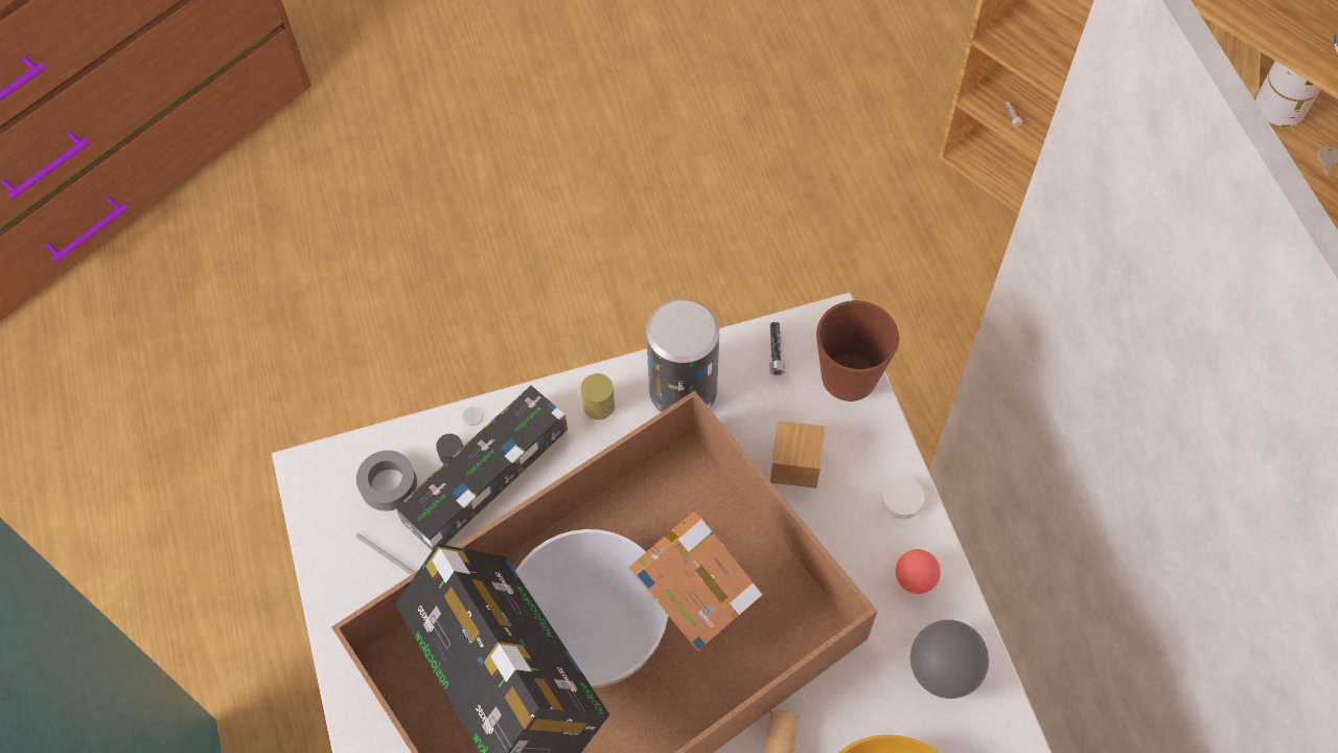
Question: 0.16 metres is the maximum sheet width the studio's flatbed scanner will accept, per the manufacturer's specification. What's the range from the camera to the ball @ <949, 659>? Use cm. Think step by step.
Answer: True size ~ 6.6 cm
Endpoints: (921, 631), (978, 688)
Apparent size = sqrt((978 - 921)**2 + (688 - 631)**2) = 81 px
Focal length ~ 1460 px
Distance from the camera = focal length * true size / apparent size = 1460 * 6.6 / 81 = 119.0 cm
